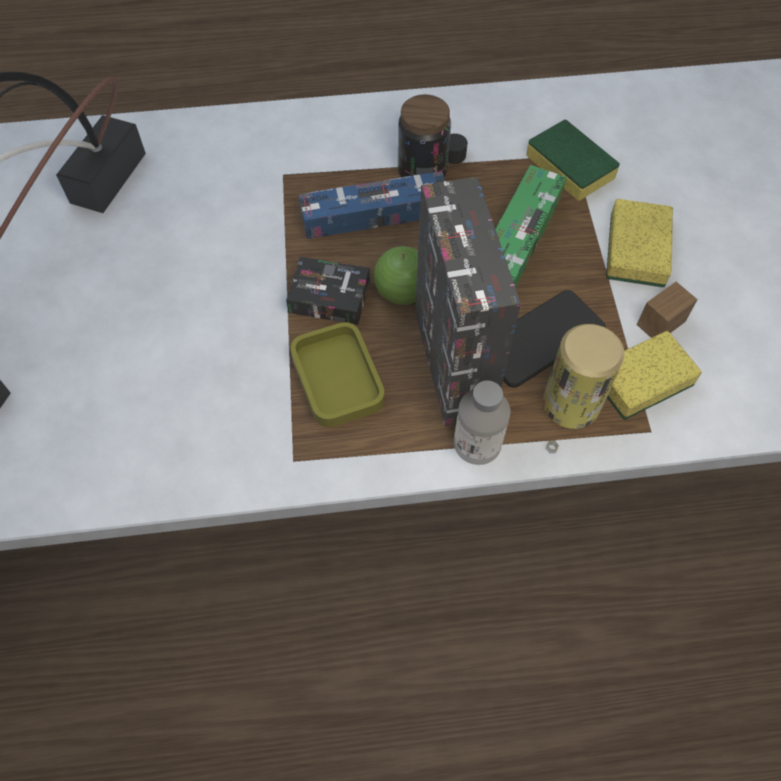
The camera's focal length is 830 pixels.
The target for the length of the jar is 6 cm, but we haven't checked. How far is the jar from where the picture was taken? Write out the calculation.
Real size ≈ 9.8 cm
Edge pixels: (423, 173), (425, 94)
Apparent size = sqrt((425 - 423)^2 + (173 - 94)^2) = 79 px
Distance = focal length * real size / apparent size = 830 * 9.8 / 79 = 103.0 cm
